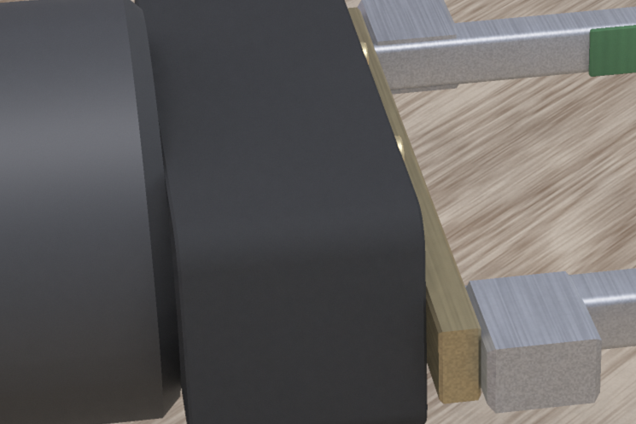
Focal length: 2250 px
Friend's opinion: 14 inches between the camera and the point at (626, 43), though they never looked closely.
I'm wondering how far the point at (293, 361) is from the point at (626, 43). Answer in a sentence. Between the point at (626, 43) and the point at (293, 361), the distance is 4.3 inches.
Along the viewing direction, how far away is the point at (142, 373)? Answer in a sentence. Seen from the camera, the point at (142, 373) lies at a depth of 13.1 inches.
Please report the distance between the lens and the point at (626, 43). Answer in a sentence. The depth at the point at (626, 43) is 15.7 inches.
